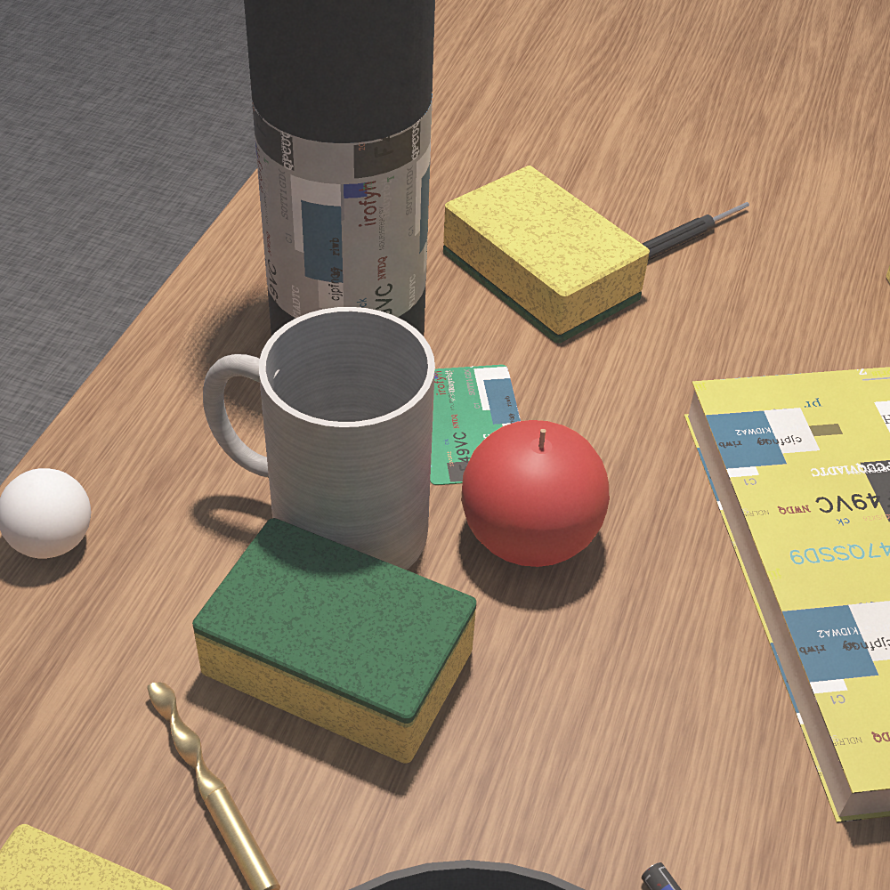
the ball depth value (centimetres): 59
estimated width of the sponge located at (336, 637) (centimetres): 8
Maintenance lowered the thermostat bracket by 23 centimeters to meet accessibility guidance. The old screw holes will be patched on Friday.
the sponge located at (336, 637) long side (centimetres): 11
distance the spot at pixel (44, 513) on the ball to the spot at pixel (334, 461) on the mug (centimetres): 15
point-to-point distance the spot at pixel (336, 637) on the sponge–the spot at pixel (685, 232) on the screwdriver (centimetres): 39
